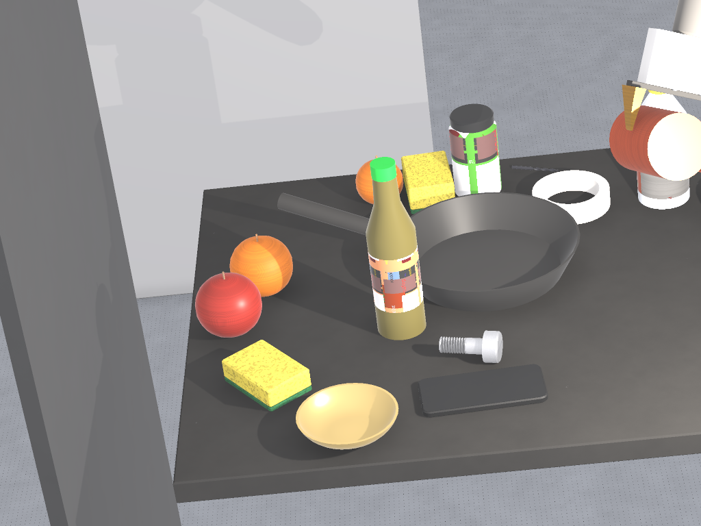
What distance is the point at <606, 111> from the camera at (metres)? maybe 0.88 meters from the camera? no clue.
Looks like 4.85 meters.
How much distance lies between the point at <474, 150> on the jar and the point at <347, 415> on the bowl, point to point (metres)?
Straight line: 0.5 meters.
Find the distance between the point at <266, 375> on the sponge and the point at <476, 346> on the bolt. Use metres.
I'd say 0.25 meters.
